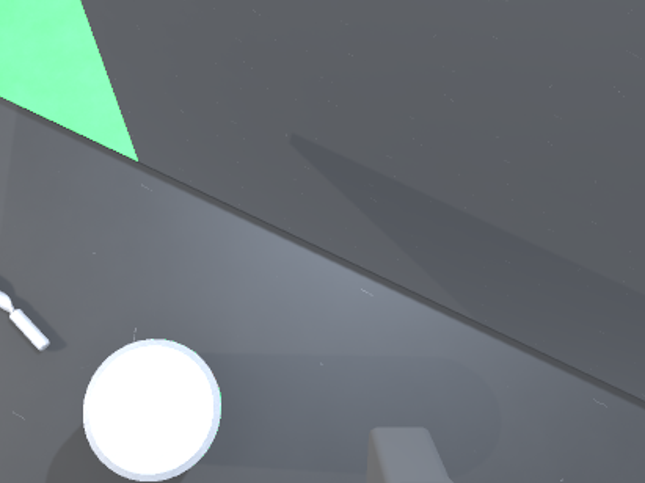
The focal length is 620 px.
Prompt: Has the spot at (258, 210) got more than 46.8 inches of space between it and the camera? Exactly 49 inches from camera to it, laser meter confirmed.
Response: Yes.

